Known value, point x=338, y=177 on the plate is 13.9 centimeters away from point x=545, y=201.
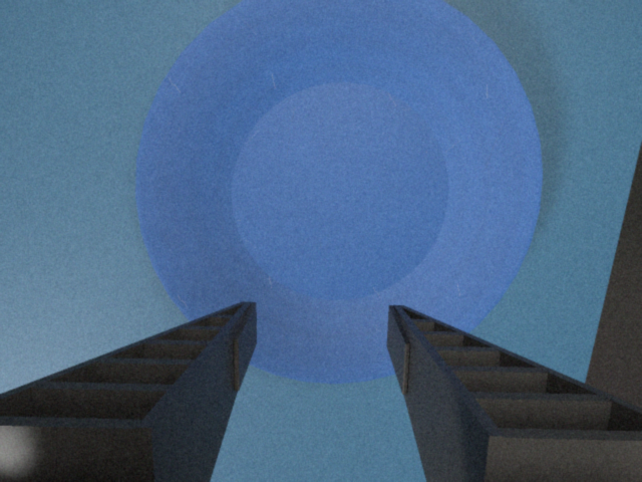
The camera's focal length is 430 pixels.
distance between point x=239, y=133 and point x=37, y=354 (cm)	19.7
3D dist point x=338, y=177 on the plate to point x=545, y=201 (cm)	13.9
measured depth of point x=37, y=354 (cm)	27.9
